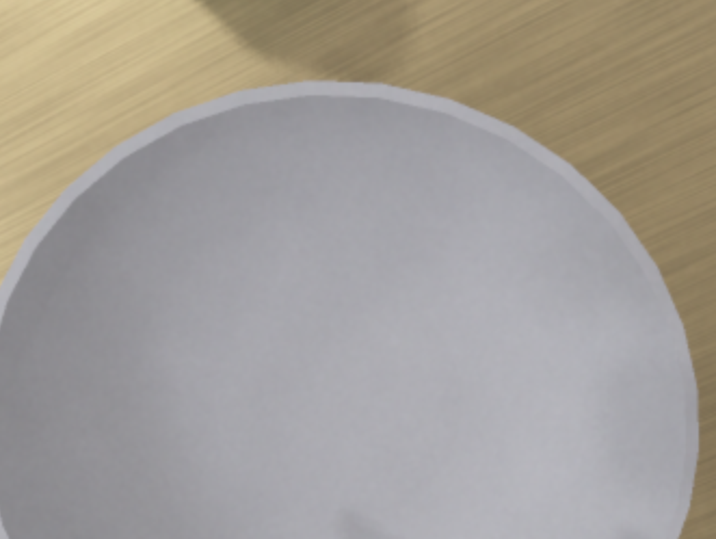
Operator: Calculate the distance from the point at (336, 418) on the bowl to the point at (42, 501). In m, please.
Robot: Looks like 0.083 meters.
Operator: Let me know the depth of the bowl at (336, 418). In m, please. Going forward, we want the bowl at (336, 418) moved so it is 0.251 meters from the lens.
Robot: Its depth is about 0.239 meters.
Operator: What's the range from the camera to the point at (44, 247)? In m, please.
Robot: Its depth is about 0.194 meters.
